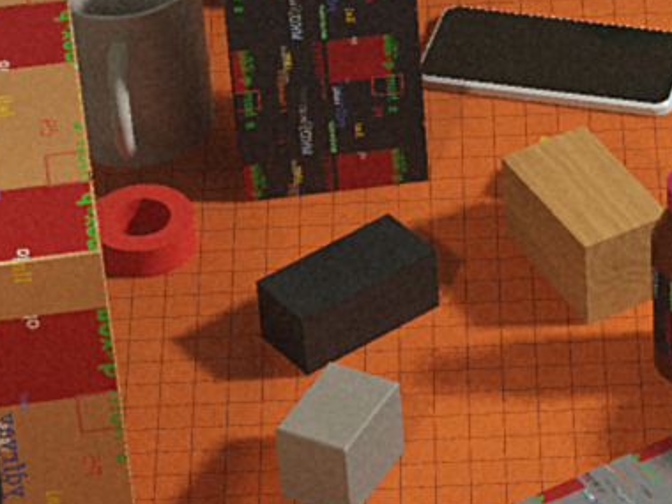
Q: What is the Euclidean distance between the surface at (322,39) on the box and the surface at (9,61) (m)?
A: 0.32 metres
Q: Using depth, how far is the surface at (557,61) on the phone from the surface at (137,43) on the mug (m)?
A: 0.25 metres
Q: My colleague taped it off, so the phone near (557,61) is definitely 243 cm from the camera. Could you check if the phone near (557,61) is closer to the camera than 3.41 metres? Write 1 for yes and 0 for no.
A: 1
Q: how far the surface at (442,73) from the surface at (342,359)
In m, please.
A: 0.24 metres
